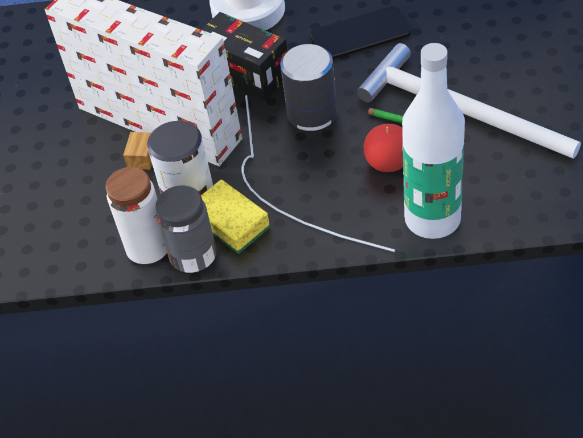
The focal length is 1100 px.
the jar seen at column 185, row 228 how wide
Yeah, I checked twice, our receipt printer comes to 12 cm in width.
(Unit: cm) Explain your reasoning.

Distance from the camera ≈ 141.5 cm
Endpoints: (162, 235), (210, 221)
Apparent span = sqrt((210 - 162)^2 + (235 - 221)^2) = 50 px
Real span = distance from the camera * apparent span / focal length = 141.5 * 50 / 1100 = 6.4 cm
